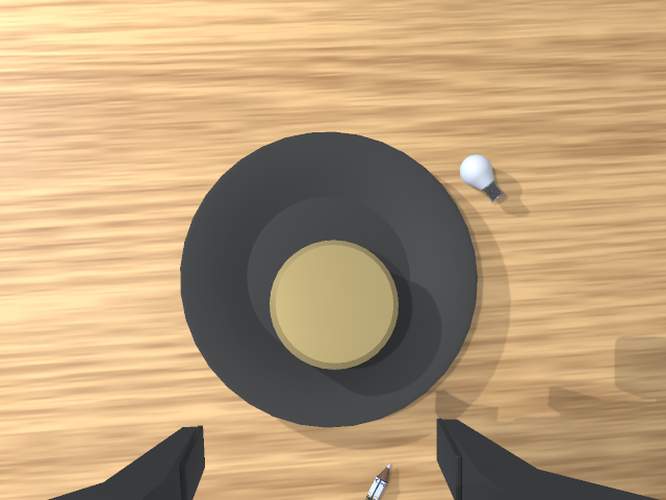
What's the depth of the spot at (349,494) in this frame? 0.377 m, roughly.
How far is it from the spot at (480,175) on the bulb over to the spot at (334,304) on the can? Looks like 0.146 m.
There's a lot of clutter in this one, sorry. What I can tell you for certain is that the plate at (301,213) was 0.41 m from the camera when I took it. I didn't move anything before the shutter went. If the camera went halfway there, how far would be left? That would be 0.205 m.
